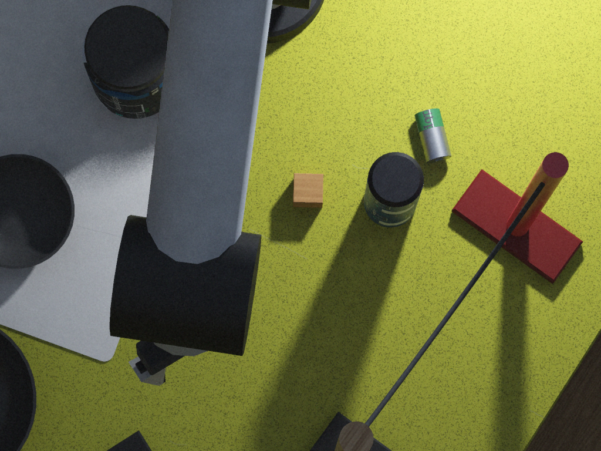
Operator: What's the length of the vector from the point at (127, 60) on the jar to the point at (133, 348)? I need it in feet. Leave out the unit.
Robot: 1
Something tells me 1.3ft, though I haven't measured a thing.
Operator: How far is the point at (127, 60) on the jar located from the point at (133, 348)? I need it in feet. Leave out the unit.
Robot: 1
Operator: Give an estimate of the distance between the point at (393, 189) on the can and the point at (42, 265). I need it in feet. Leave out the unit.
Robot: 1.2
